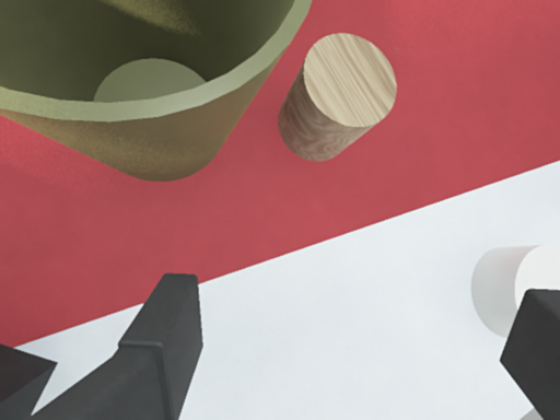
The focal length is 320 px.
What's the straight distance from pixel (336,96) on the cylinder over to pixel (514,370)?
10 centimeters
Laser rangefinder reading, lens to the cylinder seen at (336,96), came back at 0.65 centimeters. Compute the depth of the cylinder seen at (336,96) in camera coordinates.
About 11 centimeters, going by the photo. Is 0.65 centimeters a typo?
